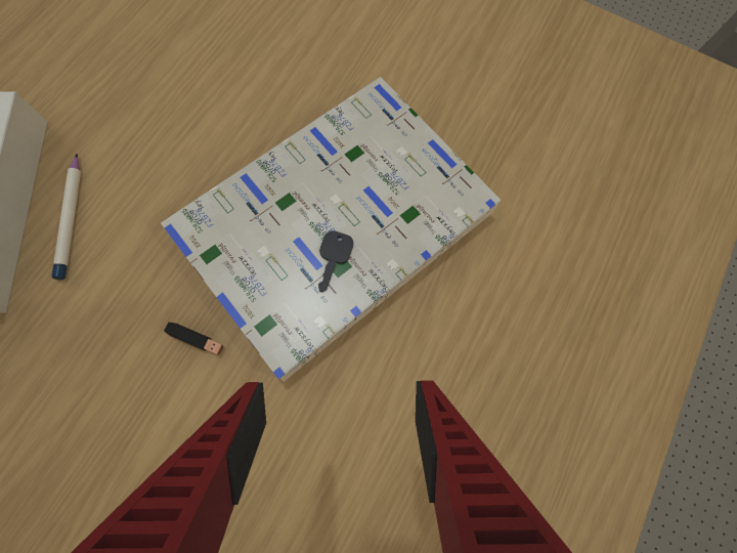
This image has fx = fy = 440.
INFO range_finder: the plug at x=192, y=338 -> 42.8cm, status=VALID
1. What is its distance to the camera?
42.8cm
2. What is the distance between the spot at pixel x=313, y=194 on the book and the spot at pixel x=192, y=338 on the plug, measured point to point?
18.7cm
